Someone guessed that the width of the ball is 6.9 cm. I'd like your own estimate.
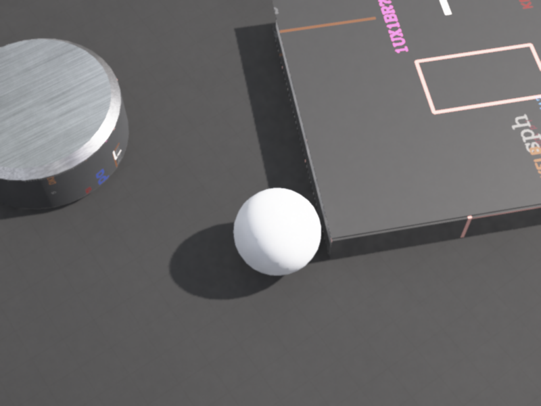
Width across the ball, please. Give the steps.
Distance ~ 37.8 cm
Edge pixels: (234, 231), (320, 231)
Size in the image = 320 - 234 = 86 px
Focal length ~ 840 px
Physical size = distance * size in the image / focal length = 37.8 * 86 / 840 = 3.9 cm
